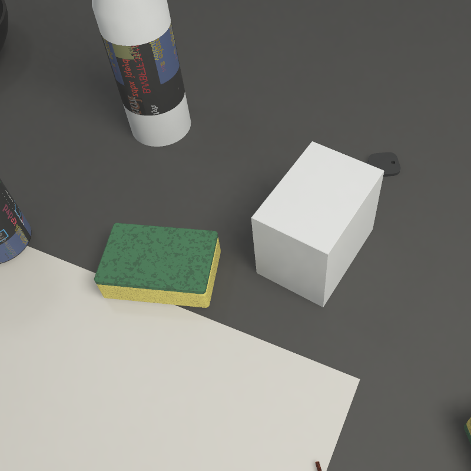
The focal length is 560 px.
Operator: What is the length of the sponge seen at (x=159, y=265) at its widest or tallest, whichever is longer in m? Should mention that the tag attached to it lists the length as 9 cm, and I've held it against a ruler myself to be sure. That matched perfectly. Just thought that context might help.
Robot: 0.09 meters
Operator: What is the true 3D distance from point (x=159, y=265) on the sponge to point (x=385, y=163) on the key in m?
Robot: 0.23 meters
